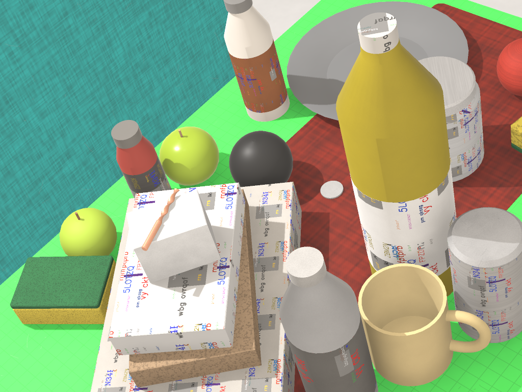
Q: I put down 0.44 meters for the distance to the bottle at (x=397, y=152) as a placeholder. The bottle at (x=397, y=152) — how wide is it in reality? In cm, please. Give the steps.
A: Depth ≈ 81.9 cm
Opposite edges: (347, 161), (448, 150)
Apparent span = sqrt((448 - 347)^2 + (161 - 150)^2) = 102 px
Focal length ≈ 970 px
Physical span = depth * apparent span / focal length = 81.9 * 102 / 970 = 8.6 cm
